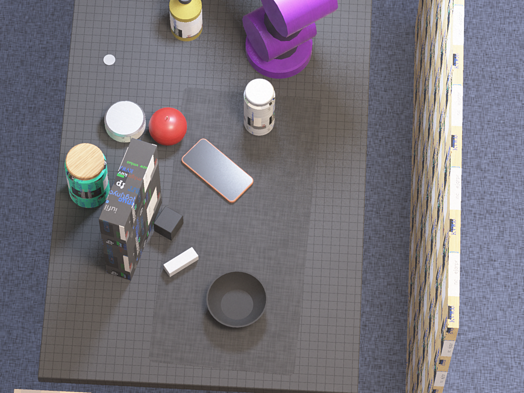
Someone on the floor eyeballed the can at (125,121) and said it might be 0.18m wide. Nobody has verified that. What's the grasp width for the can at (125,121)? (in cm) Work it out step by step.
Distance ≈ 459.3 cm
Edge pixels: (104, 121), (145, 121)
Apparent size = 145 − 104 = 41 px
Focal length ≈ 2210 px
Actual size = distance × apparent size ÷ focal length = 459.3 × 41 ÷ 2210 = 8.5 cm
